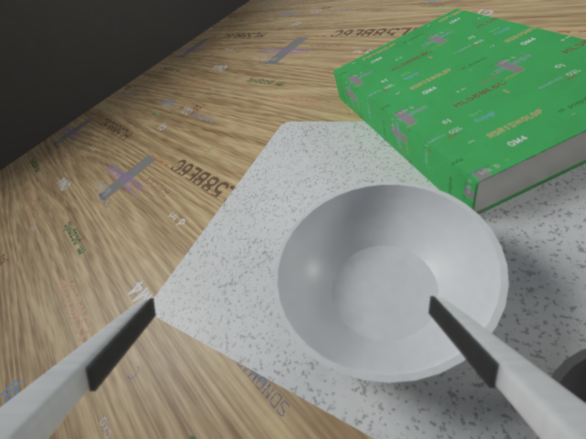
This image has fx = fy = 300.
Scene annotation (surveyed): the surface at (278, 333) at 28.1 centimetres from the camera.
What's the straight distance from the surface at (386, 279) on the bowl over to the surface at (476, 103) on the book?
21.2 centimetres.

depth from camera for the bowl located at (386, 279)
27.3 centimetres.

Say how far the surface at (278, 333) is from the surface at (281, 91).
48.3 centimetres.

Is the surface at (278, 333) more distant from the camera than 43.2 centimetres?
No.

